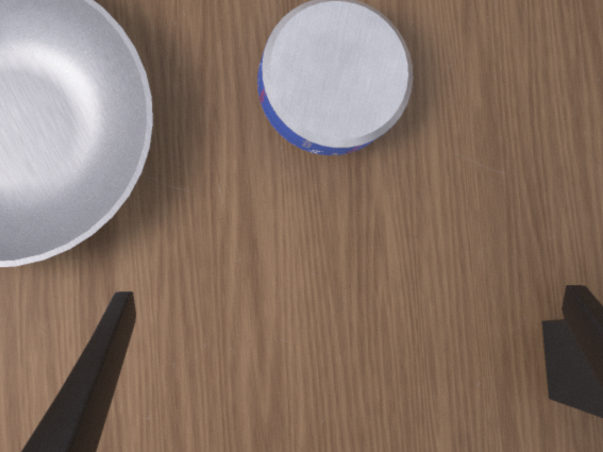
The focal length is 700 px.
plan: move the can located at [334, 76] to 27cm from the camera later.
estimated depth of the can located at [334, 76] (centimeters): 38
